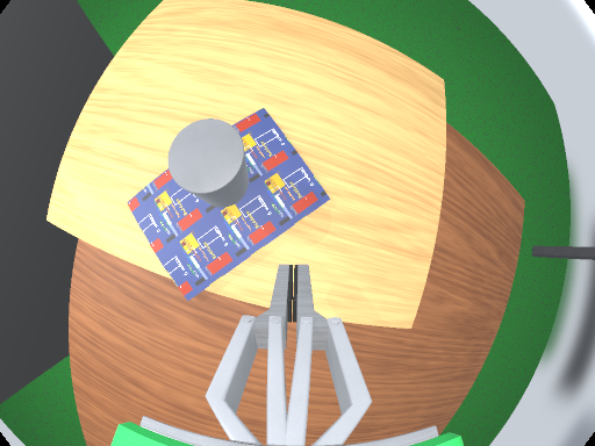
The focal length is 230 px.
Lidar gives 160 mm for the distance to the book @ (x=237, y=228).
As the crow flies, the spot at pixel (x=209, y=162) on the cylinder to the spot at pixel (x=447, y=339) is 300 mm.
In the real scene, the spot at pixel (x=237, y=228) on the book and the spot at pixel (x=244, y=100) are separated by 112 mm, point to point.
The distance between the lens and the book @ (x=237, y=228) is 160 mm.
